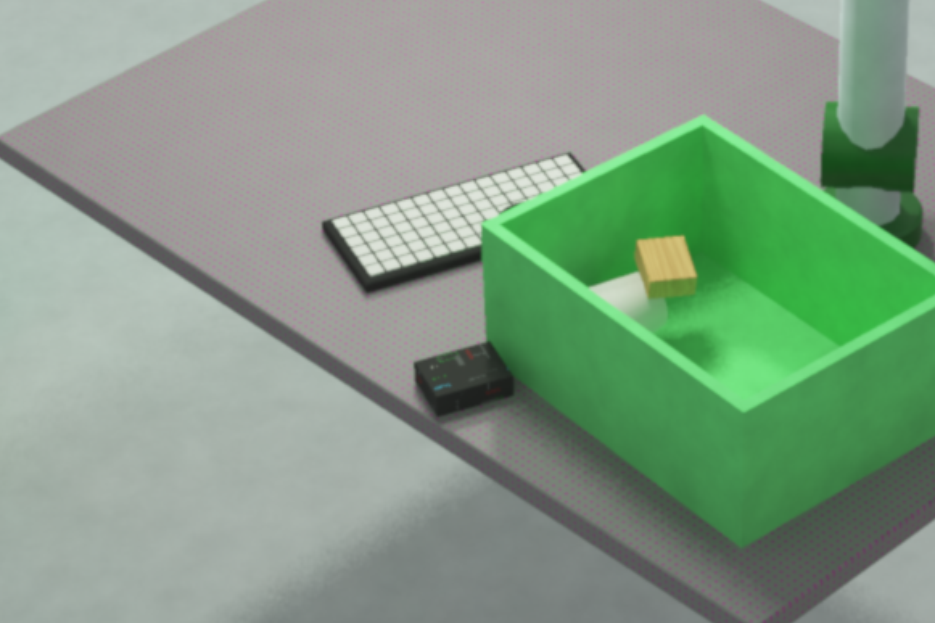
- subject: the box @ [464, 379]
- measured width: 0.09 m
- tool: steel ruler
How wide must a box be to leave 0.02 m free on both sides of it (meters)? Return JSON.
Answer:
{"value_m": 0.13}
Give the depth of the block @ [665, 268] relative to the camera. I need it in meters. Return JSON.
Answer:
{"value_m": 3.35}
